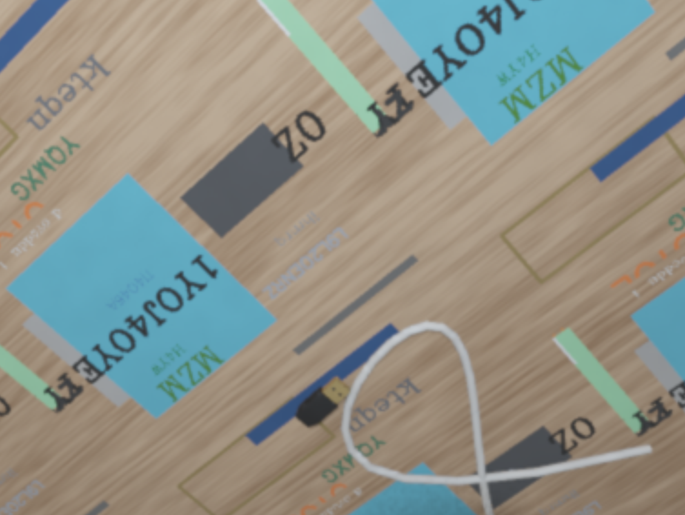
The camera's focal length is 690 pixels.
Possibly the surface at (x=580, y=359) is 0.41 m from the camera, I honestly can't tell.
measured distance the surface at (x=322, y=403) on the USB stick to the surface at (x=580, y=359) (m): 0.155
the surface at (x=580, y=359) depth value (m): 0.424
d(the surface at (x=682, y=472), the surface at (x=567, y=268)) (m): 0.169
